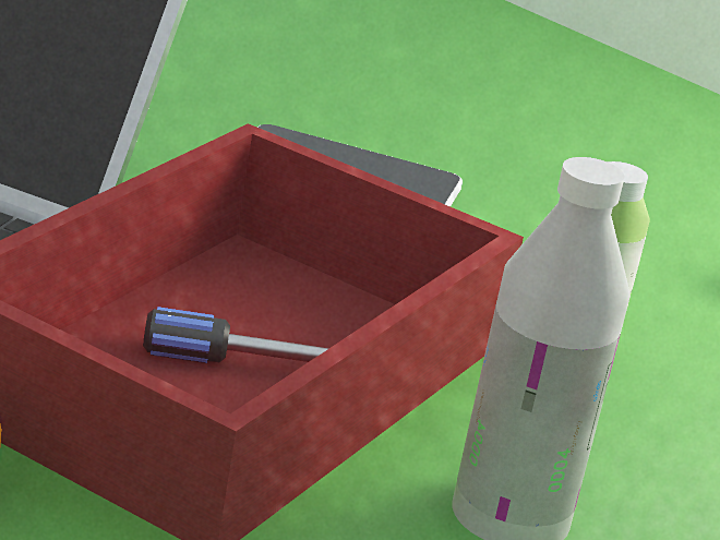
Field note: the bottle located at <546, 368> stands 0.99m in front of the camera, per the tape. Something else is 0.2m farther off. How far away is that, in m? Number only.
1.19
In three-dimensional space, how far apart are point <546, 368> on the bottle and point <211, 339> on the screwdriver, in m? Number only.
0.225
